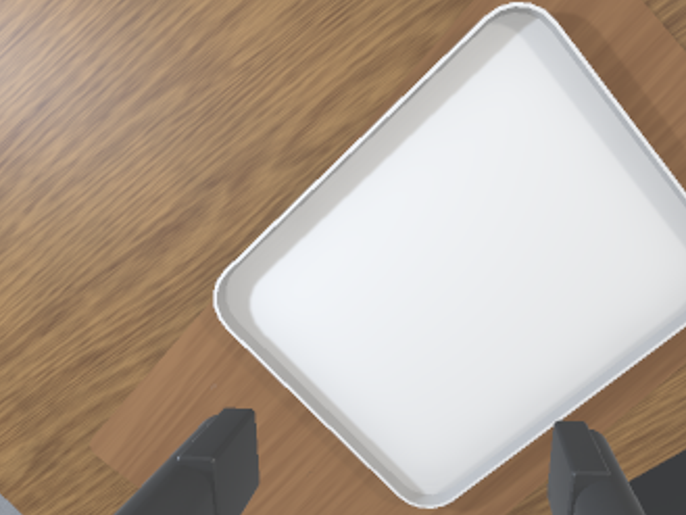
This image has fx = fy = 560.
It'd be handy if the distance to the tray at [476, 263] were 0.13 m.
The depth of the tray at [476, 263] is 0.373 m.
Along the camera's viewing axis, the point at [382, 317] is 0.395 m out.
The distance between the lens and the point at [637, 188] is 0.341 m.
